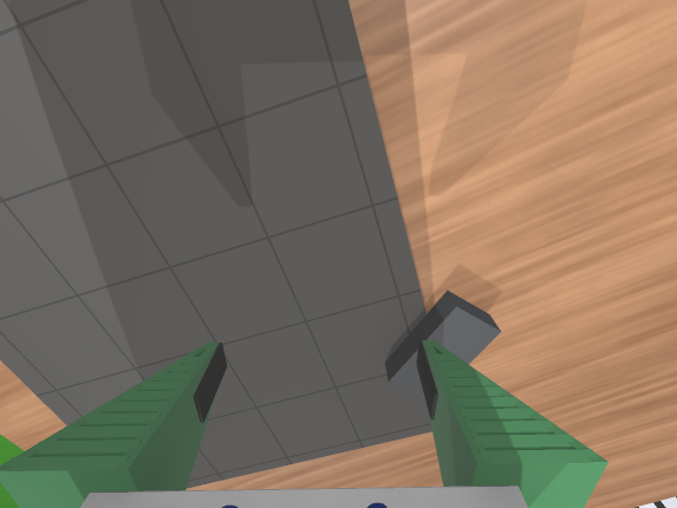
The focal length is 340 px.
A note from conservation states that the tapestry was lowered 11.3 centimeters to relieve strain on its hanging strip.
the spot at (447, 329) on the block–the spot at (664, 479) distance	28.2 centimeters
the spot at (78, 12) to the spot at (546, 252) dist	24.2 centimeters
